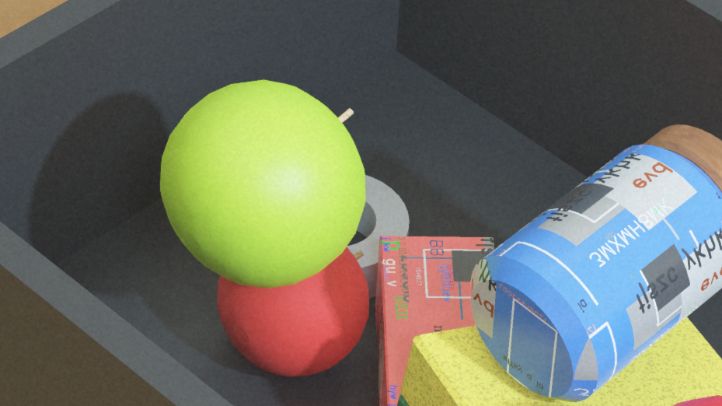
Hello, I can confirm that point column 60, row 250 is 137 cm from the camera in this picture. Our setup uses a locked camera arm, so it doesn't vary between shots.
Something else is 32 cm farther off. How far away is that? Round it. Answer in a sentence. It works out to 169 cm.
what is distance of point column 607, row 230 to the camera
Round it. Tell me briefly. Depth: 116 cm.
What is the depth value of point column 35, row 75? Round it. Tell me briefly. Depth: 128 cm.
